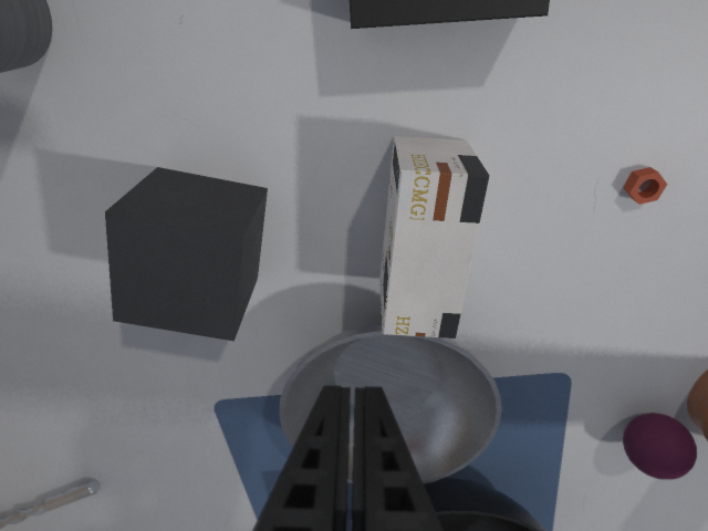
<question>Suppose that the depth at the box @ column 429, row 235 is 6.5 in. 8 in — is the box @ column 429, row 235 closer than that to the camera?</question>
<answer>Yes</answer>
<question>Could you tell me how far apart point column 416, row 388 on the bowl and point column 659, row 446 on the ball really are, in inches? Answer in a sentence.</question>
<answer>As the crow flies, point column 416, row 388 on the bowl to point column 659, row 446 on the ball is 4.9 in.</answer>
